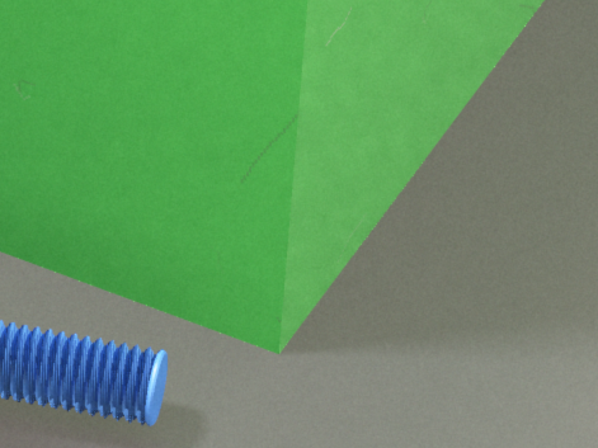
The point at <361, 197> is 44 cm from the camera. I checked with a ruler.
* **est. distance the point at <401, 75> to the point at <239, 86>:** 3.5 cm
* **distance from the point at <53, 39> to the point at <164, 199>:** 2.2 cm
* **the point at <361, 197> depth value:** 44 cm
